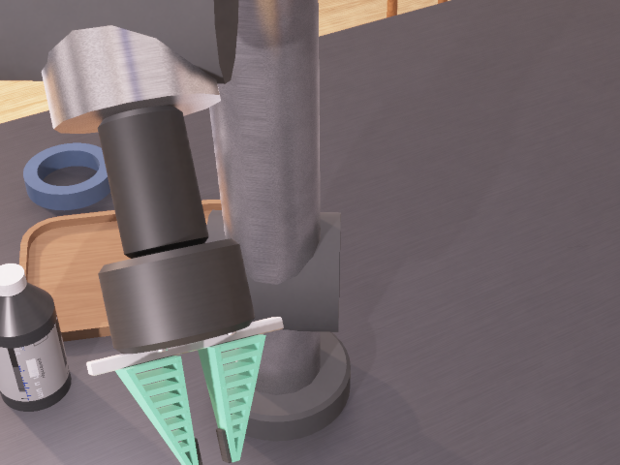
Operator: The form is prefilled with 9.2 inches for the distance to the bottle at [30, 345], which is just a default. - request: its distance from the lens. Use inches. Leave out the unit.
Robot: 35.9
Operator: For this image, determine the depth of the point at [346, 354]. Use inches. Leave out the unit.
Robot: 38.3
